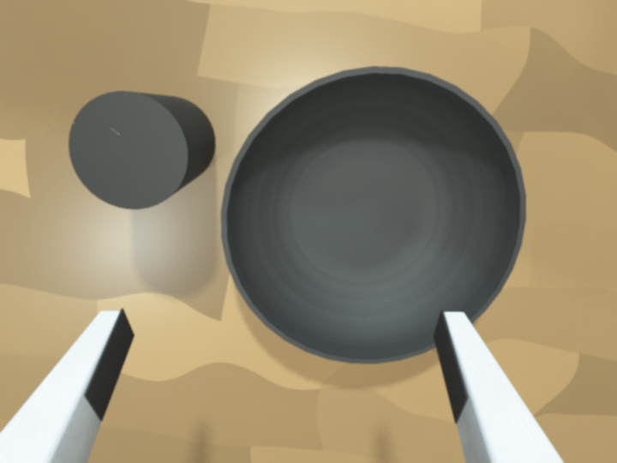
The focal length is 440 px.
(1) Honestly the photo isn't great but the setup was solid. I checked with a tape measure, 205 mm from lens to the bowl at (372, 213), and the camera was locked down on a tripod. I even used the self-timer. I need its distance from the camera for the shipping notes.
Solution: 205 mm
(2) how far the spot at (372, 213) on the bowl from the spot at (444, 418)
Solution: 125 mm
